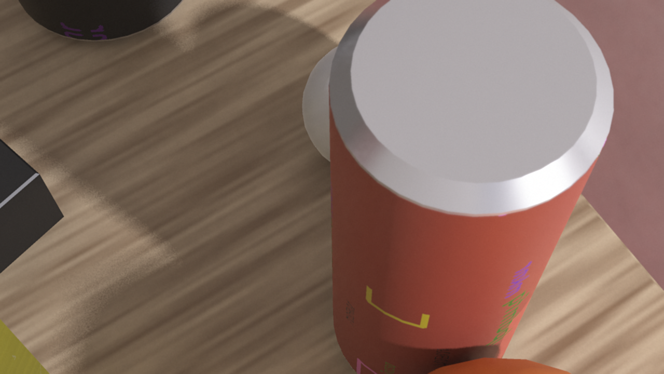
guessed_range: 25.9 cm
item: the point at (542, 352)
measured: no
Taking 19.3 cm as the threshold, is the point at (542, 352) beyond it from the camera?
yes
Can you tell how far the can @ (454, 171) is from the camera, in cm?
17.3
